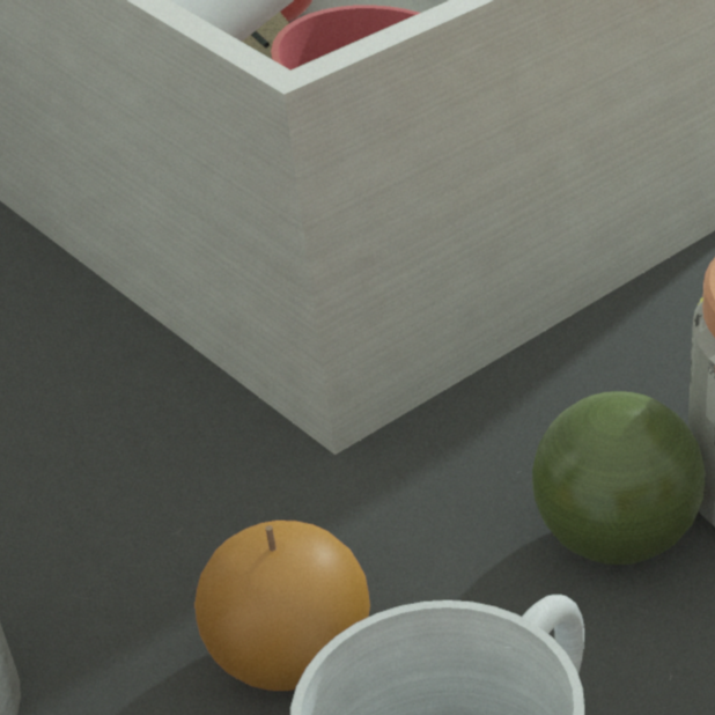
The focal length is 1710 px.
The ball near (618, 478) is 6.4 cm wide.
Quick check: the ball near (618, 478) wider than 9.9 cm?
no
